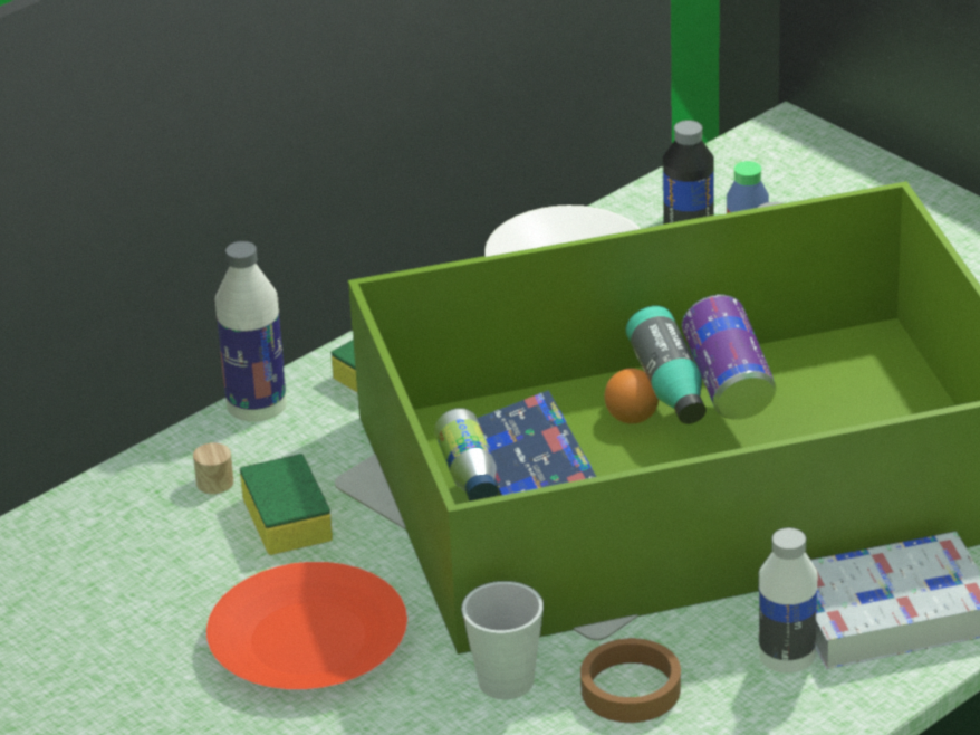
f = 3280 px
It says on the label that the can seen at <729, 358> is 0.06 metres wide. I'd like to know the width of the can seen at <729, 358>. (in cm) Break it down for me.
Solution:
True span ≈ 6.0 cm (your figure)
So the width is 6.0 cm.
